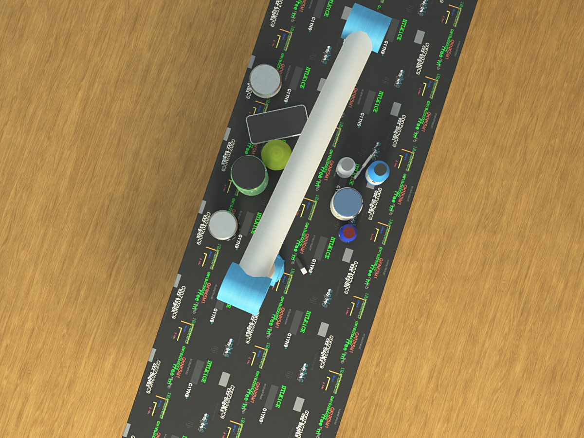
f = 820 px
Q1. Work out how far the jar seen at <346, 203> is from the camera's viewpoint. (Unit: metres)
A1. Around 2.02 m

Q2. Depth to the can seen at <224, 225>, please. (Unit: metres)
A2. Around 2.03 m

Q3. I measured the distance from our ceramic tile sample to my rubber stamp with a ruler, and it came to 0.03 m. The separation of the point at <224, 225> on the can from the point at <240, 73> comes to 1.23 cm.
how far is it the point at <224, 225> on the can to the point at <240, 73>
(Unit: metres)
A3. That 1.23 cm doesn't fit this picture. I'd estimate 1.23 m.

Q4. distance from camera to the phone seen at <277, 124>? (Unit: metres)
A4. Around 2.15 m

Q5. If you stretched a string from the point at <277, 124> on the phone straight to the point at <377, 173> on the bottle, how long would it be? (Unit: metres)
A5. Around 0.31 m

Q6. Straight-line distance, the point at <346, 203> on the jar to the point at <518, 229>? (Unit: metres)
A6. Around 1.29 m

